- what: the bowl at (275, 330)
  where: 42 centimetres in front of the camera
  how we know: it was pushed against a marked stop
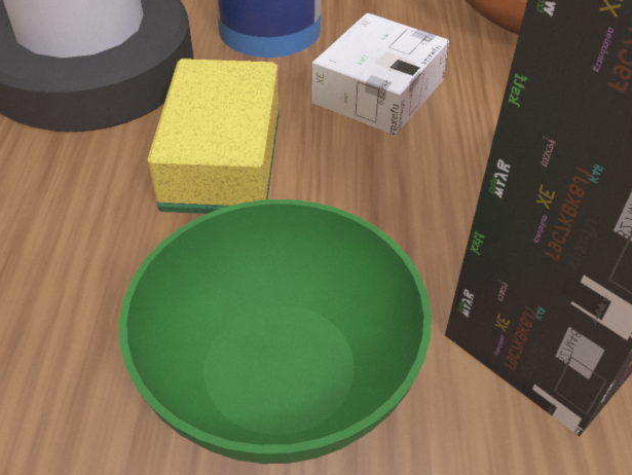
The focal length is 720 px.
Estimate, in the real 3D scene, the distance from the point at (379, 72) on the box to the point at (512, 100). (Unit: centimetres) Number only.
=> 25.2
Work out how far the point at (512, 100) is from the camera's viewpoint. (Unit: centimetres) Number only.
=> 29.5
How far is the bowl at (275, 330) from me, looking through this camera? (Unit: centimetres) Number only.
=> 42
